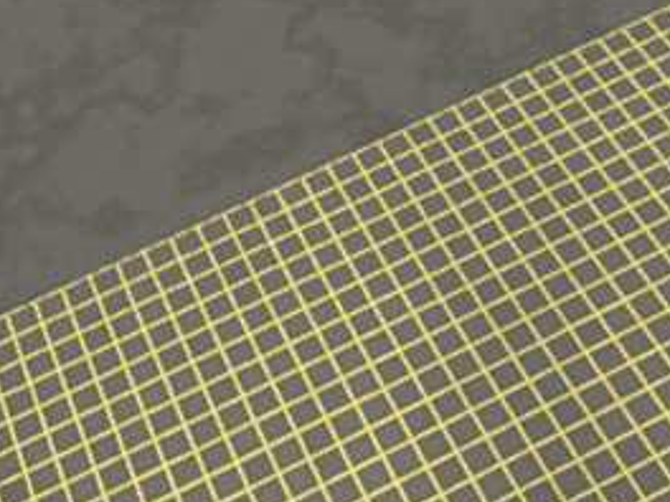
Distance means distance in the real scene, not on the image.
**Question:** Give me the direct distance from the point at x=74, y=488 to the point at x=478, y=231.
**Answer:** roughly 0.214 m

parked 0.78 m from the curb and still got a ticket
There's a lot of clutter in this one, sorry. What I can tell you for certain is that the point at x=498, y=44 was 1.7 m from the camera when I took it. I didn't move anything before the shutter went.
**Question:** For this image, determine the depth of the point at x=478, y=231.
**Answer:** roughly 0.494 m

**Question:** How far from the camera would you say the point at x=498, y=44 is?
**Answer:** 1.7 m

